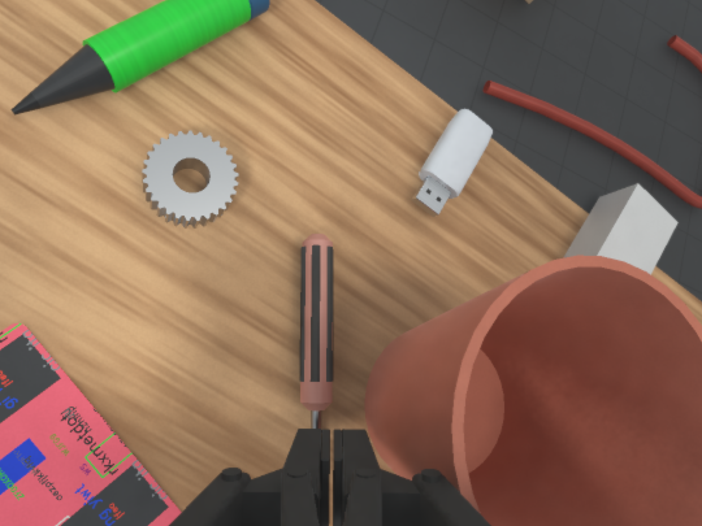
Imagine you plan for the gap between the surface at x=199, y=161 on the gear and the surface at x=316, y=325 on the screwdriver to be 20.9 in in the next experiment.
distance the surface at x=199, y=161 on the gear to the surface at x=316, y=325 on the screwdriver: 2.8 in
